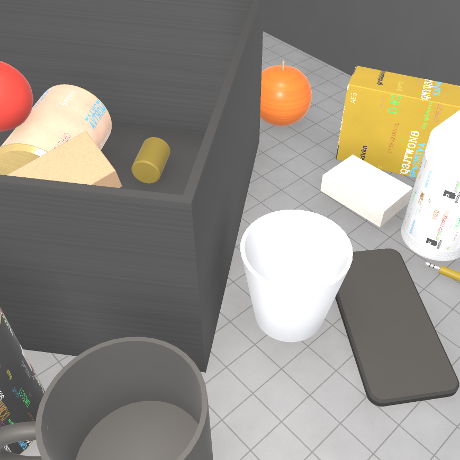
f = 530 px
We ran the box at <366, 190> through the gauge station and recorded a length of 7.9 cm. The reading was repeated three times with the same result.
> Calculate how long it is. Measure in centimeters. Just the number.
7.9
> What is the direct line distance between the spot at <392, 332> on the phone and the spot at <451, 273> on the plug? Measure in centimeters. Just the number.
9.1
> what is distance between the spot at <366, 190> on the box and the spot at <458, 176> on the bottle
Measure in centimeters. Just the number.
11.3
